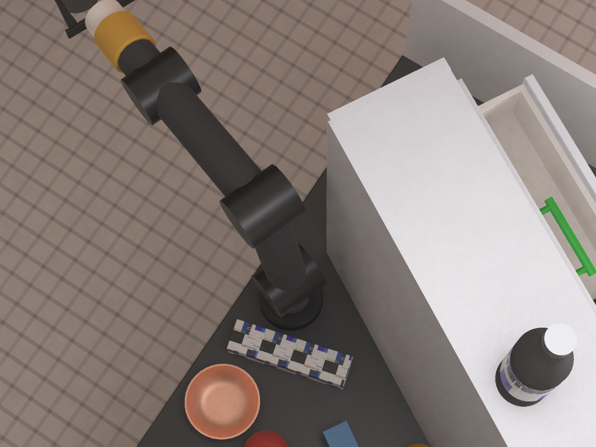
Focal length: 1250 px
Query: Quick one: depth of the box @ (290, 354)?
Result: 1.95 metres.
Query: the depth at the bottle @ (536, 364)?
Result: 1.21 metres.
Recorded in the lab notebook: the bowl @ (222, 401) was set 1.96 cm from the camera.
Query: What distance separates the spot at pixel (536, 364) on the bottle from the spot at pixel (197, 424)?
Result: 0.85 metres.
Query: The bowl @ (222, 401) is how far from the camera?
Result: I think there's been a mix-up: it looks like 1.96 metres, not 1.96 cm.
